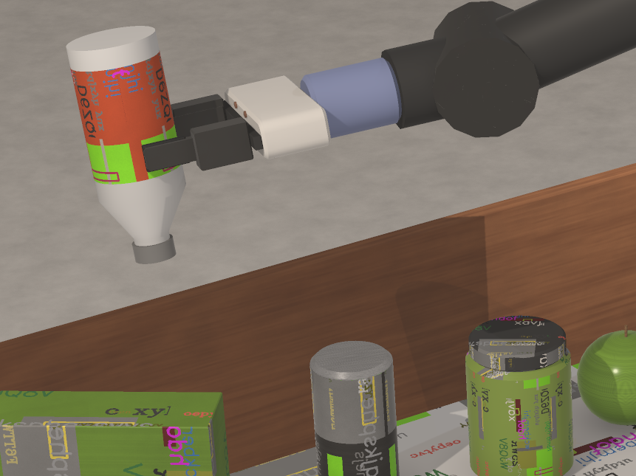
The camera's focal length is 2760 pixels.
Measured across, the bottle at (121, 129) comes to 0.06 m.
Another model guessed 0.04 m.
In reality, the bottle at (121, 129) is 0.06 m wide.
